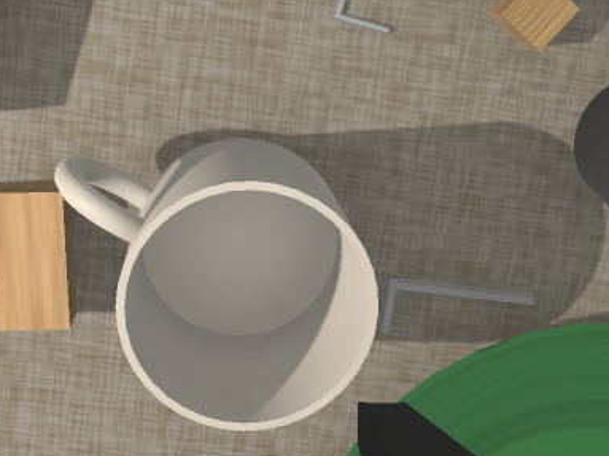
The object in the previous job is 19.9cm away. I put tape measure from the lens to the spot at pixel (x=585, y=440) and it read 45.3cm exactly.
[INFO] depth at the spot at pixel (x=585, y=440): 45.3cm
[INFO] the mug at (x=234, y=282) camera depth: 41.7cm
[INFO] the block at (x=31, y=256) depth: 38.7cm
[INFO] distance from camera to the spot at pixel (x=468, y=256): 42.9cm
